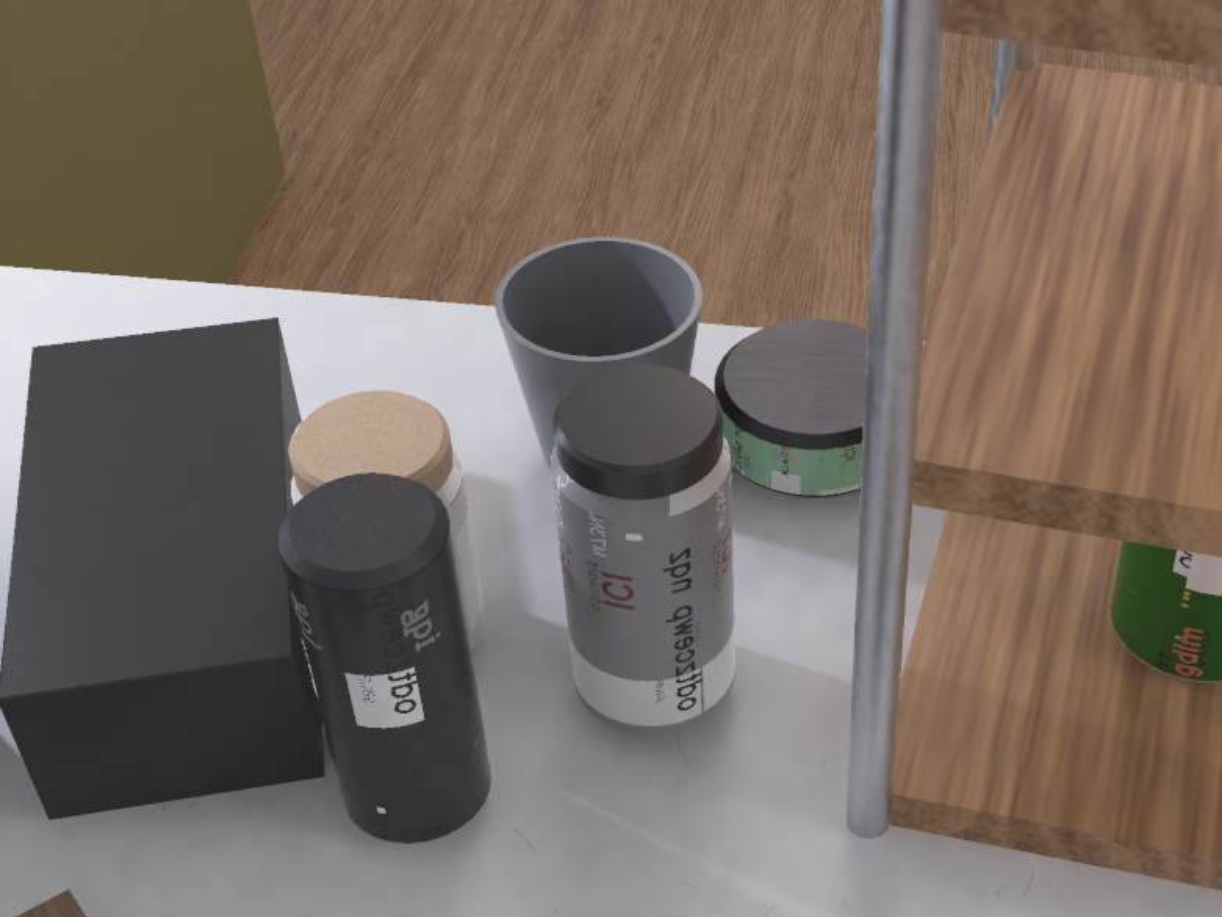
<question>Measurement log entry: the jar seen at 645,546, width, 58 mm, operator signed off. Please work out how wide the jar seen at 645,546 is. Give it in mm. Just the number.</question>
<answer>58</answer>
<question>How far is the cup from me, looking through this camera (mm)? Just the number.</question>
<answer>815</answer>
